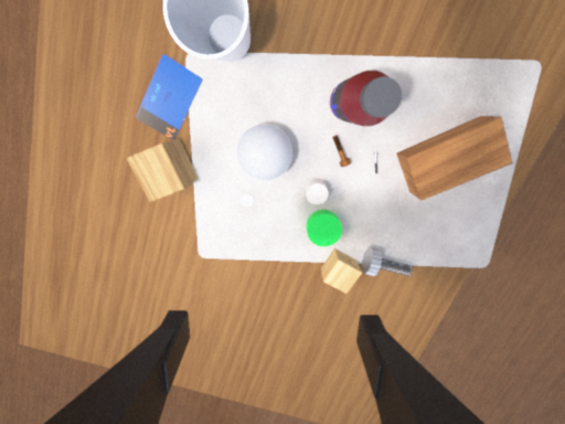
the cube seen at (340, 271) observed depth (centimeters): 41
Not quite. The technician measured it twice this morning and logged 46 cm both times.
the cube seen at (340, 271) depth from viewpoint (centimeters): 46
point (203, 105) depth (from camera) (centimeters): 43
